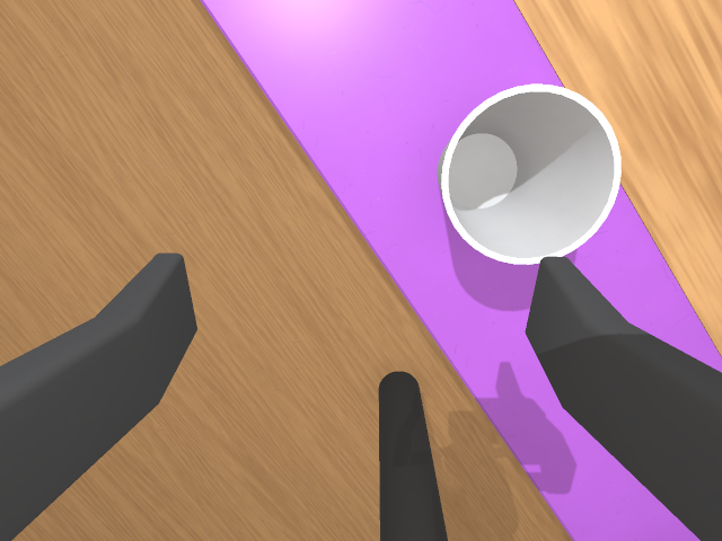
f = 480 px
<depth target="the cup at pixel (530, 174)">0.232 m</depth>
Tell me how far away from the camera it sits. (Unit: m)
0.232
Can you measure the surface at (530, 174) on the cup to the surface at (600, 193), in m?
0.062
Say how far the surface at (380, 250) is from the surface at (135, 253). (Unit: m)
0.66
